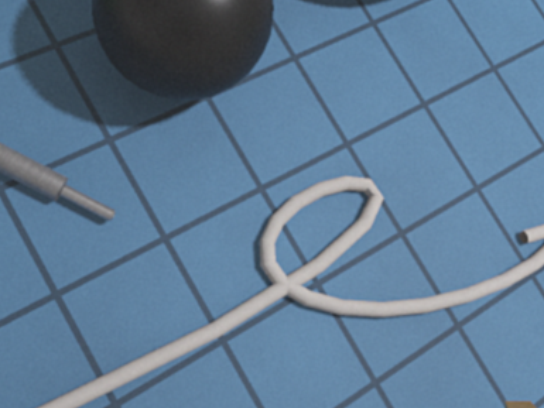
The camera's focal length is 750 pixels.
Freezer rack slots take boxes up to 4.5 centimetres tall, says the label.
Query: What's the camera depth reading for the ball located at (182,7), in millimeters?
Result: 210 millimetres
